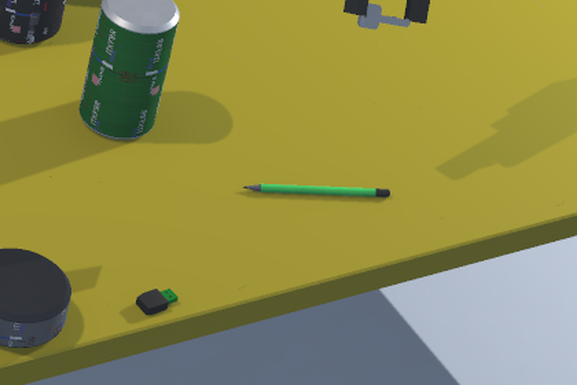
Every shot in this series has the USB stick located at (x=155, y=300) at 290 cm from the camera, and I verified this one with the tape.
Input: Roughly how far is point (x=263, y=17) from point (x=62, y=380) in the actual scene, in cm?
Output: 87 cm
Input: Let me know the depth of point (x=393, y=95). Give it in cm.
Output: 328 cm
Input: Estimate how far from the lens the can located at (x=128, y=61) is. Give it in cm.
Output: 303 cm
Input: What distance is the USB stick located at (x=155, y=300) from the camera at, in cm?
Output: 290 cm
